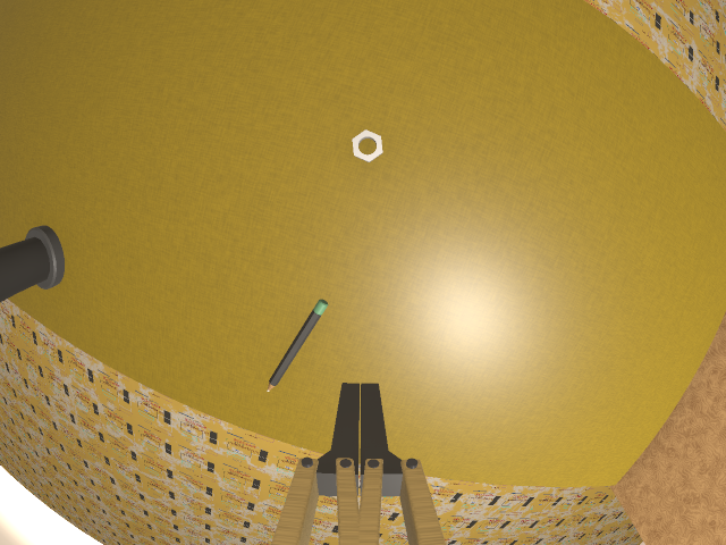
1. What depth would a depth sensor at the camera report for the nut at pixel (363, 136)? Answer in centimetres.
About 28 cm.
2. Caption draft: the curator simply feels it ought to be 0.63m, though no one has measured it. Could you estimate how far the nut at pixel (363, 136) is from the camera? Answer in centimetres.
About 28 cm.
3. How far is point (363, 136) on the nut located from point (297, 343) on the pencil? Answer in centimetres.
About 21.4 cm.
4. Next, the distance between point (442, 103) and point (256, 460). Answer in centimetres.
About 179 cm.
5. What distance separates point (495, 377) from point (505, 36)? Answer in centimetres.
About 37.4 cm.
